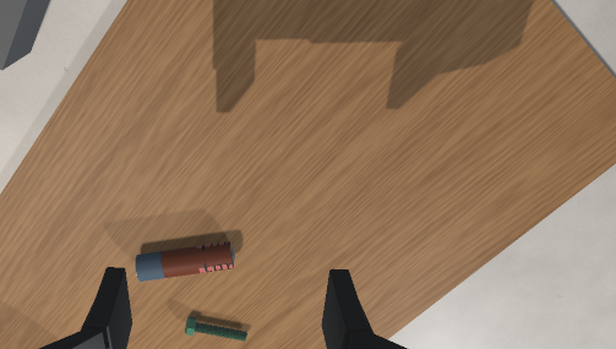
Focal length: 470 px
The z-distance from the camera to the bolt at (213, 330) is 10 in.
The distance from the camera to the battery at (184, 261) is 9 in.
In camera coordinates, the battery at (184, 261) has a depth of 9 in.
